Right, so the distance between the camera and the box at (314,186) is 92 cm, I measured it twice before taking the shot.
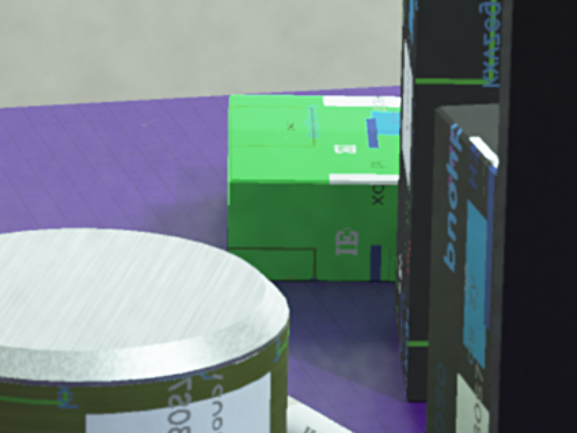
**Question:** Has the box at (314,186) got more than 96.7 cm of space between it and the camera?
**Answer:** no

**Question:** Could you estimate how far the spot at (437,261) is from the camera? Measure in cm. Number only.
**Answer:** 68.8

